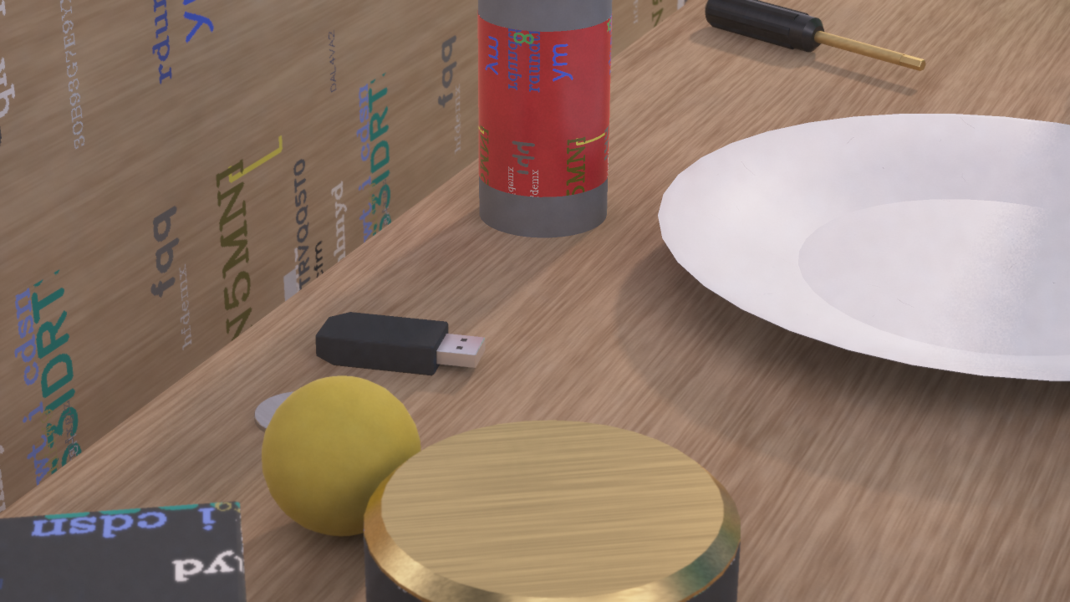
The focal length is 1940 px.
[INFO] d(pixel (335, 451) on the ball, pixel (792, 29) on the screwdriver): 44 cm
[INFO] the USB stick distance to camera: 57 cm
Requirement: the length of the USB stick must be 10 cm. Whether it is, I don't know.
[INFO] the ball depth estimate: 46 cm
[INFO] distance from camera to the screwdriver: 84 cm
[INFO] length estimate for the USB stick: 5 cm
